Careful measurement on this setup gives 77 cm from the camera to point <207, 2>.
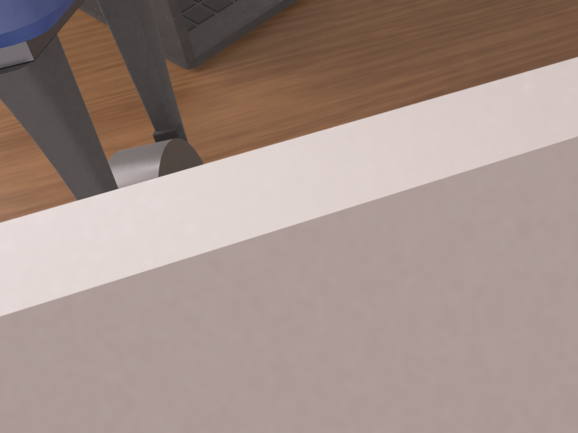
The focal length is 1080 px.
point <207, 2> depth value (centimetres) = 77
